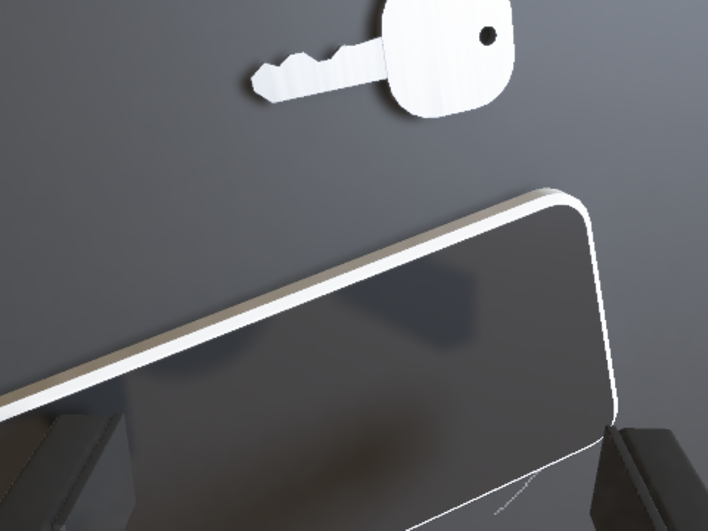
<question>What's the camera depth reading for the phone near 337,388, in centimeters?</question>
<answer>I'd say 16.1cm.</answer>
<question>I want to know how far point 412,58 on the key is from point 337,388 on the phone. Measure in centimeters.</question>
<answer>Around 7.1cm.</answer>
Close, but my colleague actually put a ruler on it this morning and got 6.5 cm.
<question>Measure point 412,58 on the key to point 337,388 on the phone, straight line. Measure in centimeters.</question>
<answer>6.5cm</answer>
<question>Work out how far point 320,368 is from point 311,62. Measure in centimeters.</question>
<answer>I get 5.8cm.</answer>
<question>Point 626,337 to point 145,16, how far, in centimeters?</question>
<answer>It comes to 12.6cm.</answer>
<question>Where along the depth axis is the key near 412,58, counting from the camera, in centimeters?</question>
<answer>Depth: 13.5cm.</answer>
